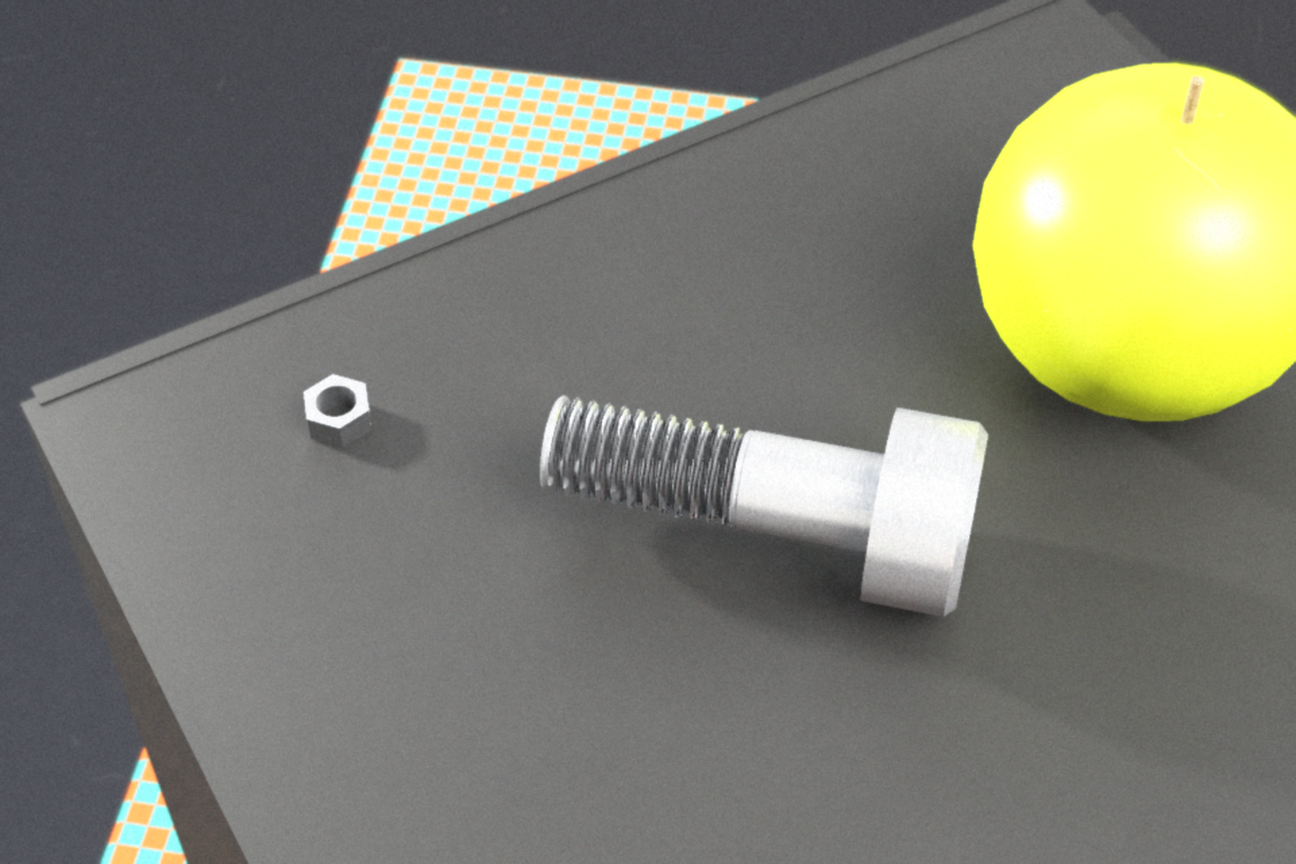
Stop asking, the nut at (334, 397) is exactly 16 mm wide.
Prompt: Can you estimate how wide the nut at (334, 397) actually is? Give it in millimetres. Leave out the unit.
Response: 16

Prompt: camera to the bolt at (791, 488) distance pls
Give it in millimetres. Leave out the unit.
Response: 511

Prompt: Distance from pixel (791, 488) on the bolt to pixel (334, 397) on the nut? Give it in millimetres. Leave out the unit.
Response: 132

